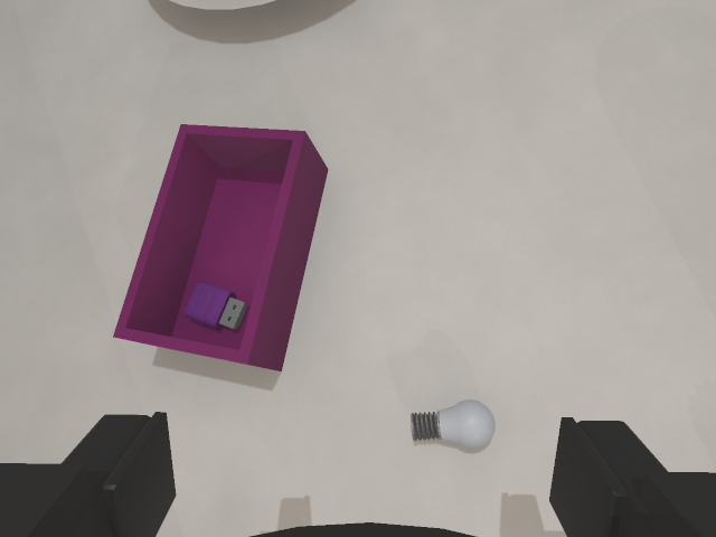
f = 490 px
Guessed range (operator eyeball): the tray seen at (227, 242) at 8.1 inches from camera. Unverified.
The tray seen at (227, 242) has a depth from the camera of 10.3 inches.
